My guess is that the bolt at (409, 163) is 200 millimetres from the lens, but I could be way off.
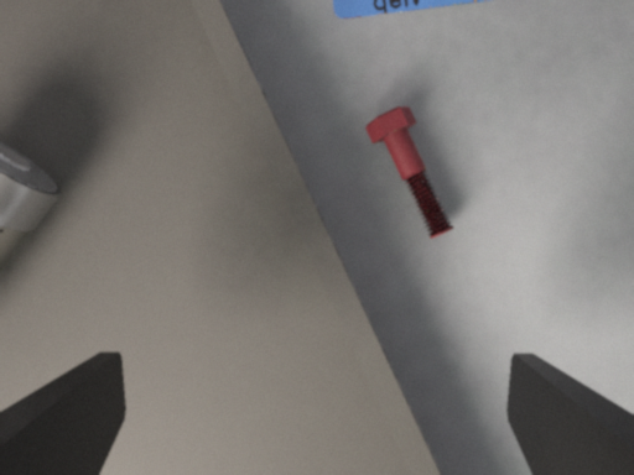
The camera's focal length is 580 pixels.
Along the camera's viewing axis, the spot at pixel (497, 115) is 175 millimetres out.
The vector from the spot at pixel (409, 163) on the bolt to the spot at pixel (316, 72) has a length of 42 millimetres.
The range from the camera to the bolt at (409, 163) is 167 millimetres.
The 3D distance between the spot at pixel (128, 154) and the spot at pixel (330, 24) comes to 74 millimetres.
